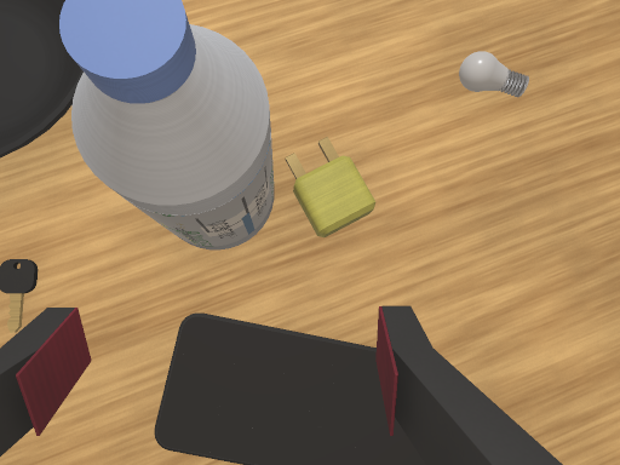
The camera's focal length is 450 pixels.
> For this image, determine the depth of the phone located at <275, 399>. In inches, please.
9.5
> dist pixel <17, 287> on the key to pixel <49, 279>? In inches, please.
0.6
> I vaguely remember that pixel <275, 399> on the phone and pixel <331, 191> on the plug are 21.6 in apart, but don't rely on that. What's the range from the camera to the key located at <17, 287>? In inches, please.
9.8
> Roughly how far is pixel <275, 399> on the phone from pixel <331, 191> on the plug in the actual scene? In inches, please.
4.6
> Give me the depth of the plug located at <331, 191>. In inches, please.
9.9
